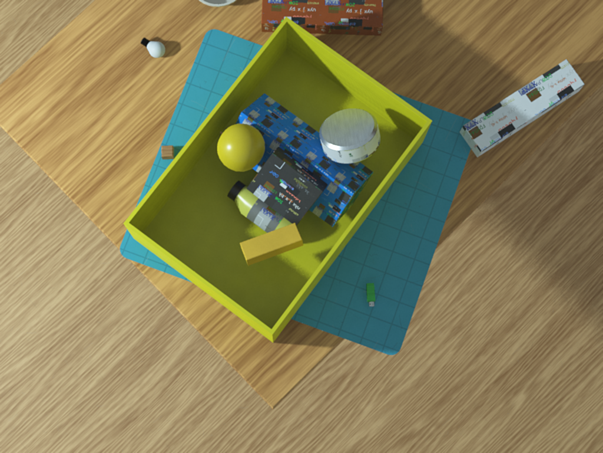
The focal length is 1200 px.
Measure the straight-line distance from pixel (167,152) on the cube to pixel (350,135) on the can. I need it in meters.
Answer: 0.29 metres
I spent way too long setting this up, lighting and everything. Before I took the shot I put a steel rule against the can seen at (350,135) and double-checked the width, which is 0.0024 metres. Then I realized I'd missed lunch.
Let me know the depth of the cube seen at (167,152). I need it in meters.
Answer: 1.81 metres
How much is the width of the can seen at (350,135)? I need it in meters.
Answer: That 0.0024 metres doesn't fit this picture. I'd estimate 0.08 metres.
